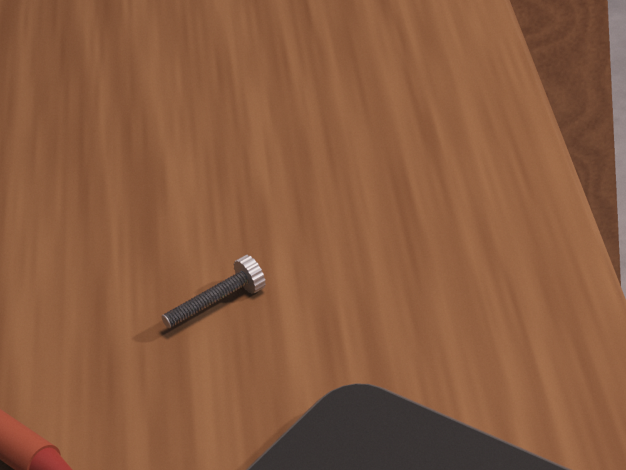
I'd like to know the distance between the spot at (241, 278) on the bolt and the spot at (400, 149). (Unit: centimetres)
around 7.1 centimeters
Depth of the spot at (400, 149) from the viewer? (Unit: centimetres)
around 48.5 centimeters
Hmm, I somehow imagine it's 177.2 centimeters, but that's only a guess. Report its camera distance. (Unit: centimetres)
around 48.5 centimeters
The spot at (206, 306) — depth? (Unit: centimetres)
around 43.6 centimeters
